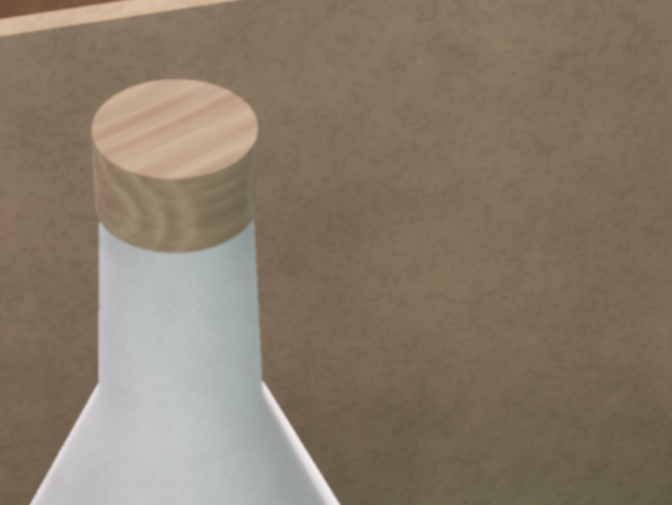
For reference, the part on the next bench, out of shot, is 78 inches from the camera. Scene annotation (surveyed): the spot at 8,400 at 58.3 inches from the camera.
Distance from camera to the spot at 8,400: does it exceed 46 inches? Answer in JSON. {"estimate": true}
